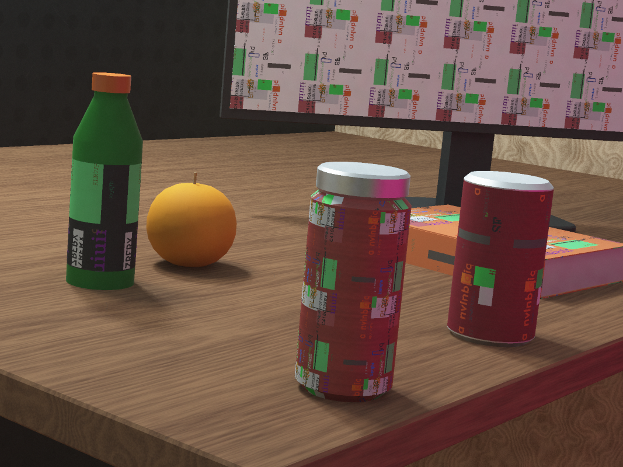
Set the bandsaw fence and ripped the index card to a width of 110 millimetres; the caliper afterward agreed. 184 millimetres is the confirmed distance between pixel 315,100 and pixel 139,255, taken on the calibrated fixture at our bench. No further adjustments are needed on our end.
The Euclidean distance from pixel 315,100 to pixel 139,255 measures 184 millimetres.
